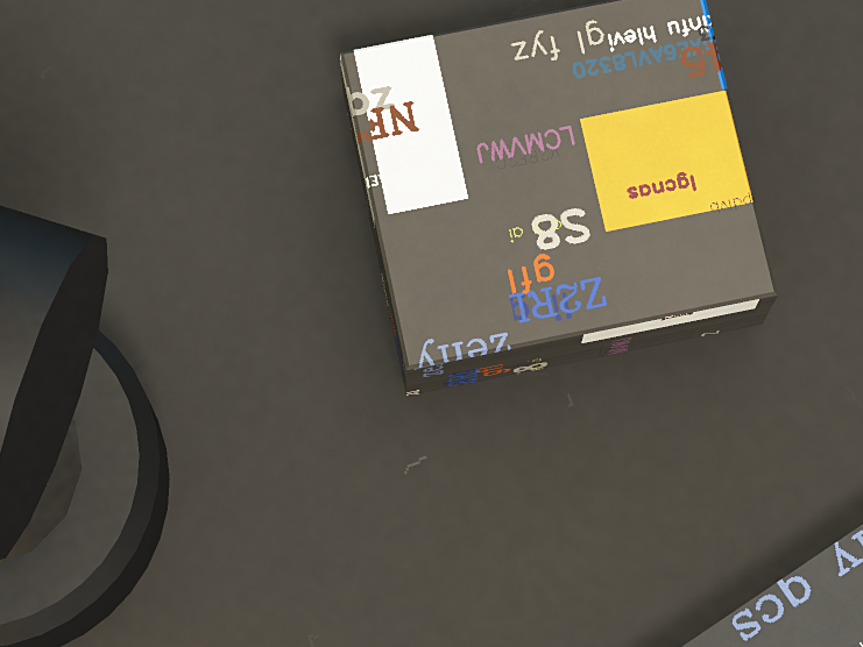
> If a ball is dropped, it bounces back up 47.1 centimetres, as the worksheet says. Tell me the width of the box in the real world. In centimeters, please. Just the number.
8.4
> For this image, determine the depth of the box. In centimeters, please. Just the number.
64
